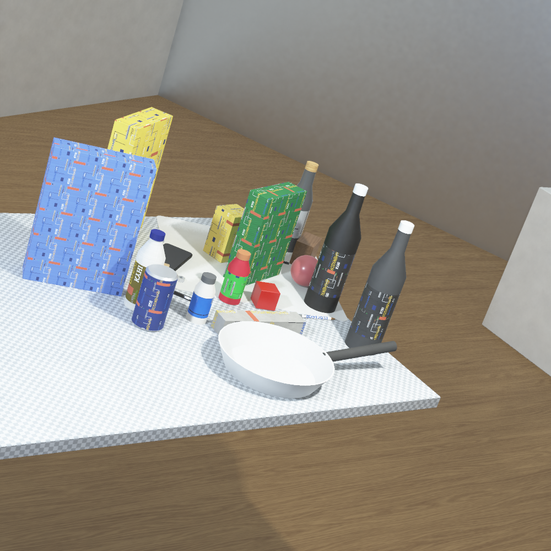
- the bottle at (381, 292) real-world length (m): 0.29
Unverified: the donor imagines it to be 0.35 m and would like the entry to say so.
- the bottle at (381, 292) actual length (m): 0.29
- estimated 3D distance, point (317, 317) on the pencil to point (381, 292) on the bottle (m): 0.2
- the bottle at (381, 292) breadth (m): 0.07
